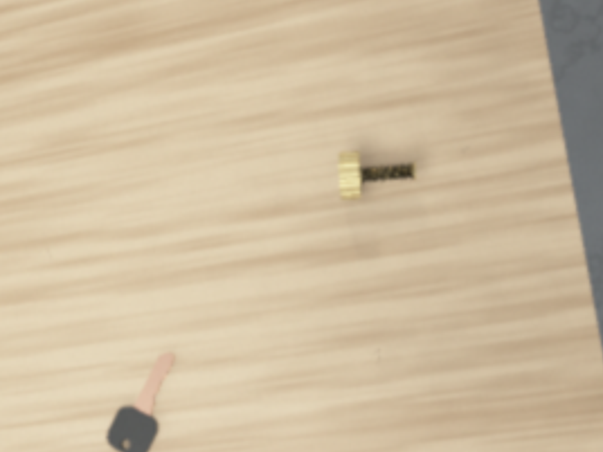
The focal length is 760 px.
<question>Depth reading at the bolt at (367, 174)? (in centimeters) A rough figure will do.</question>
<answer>31 centimeters.</answer>
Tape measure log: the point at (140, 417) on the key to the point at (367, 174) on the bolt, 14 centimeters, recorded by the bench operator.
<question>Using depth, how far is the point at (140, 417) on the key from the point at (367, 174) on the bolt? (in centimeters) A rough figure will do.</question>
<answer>14 centimeters.</answer>
